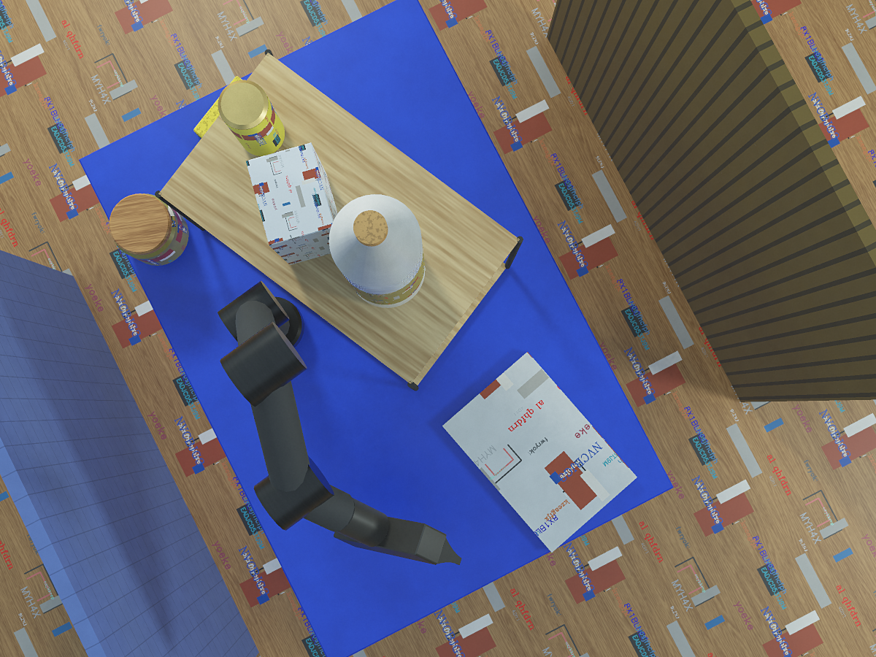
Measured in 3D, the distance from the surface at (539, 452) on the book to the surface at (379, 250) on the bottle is 58.8 cm.
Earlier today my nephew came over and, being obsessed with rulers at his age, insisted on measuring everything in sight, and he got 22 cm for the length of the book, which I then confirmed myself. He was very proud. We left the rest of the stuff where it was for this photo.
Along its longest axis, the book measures 22 cm.
